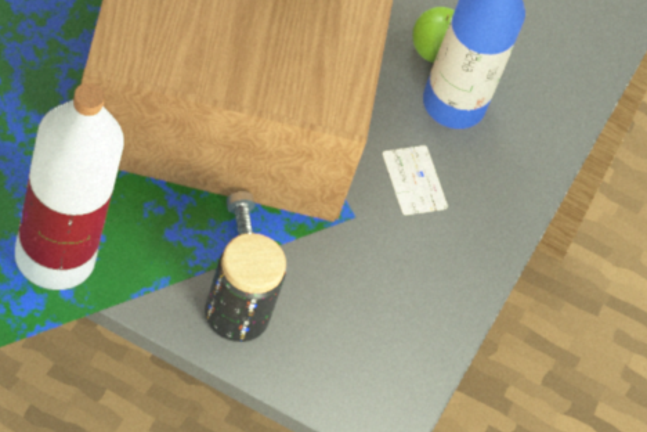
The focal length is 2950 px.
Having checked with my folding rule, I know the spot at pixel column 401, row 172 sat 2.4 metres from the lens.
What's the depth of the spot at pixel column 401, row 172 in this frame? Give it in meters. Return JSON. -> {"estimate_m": 2.4}
